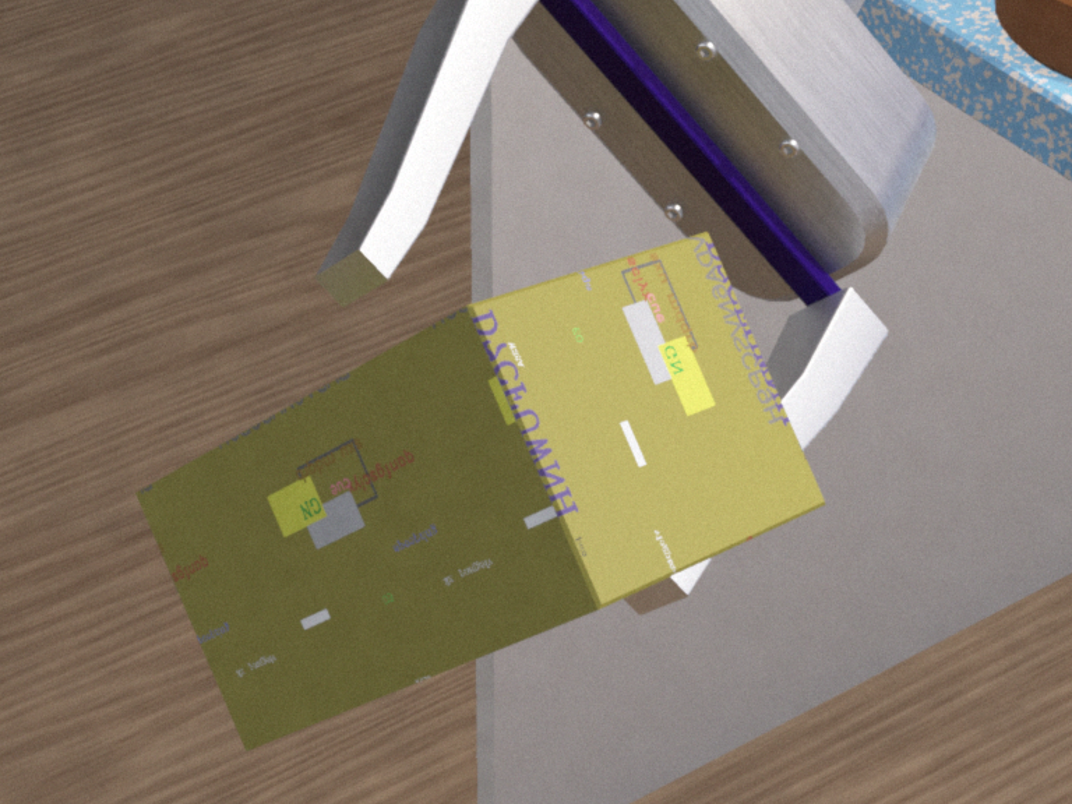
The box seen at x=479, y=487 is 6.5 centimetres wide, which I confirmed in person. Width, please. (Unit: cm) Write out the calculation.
Real size = 6.5 cm (as stated)
No estimate is needed, so the answer is 6.5 cm.
